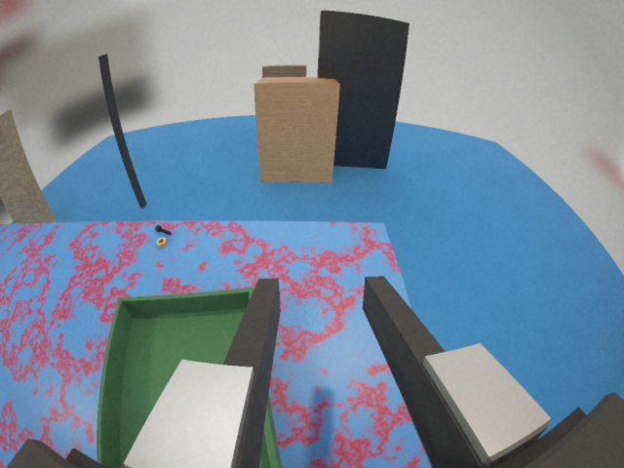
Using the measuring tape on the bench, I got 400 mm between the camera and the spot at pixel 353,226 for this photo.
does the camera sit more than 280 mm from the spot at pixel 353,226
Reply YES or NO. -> YES
